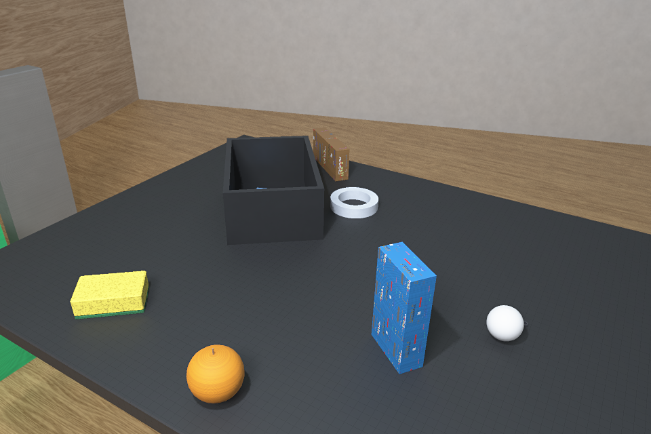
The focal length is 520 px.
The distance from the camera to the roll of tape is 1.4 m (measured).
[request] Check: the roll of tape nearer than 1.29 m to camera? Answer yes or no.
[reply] no
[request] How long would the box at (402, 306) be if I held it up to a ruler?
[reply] ~0.224 m
